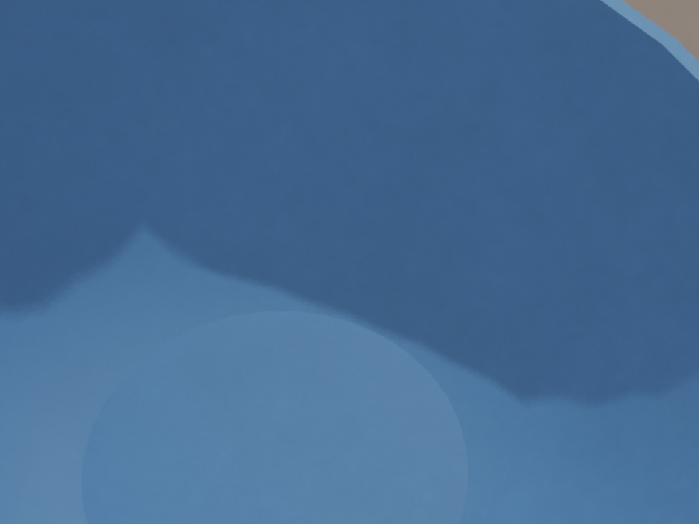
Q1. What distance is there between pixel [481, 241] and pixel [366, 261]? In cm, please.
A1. I'd say 2.5 centimeters.

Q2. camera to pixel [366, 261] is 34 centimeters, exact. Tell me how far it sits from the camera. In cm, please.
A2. The camera is 34 centimeters from pixel [366, 261].

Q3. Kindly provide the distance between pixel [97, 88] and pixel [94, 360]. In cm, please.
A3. Straight line: 5.4 centimeters.

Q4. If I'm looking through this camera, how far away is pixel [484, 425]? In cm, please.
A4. That's 31.8 centimeters.

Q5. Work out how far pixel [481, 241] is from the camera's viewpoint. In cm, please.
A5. 33.2 centimeters from the camera.

